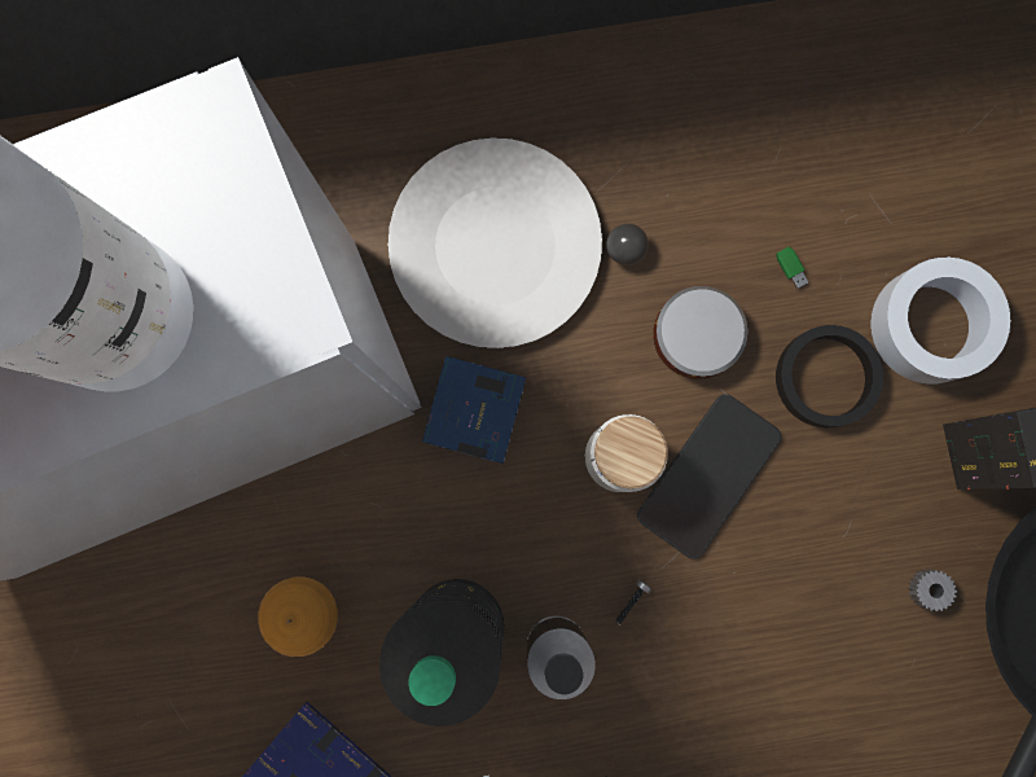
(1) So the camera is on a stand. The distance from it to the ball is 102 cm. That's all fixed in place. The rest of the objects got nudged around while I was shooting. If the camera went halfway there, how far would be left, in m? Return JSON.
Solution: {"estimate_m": 0.51}
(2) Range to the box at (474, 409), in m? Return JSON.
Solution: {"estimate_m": 1.016}
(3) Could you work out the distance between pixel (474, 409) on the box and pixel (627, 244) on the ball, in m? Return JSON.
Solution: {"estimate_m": 0.21}
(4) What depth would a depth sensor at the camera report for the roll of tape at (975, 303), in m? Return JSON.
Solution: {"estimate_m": 1.028}
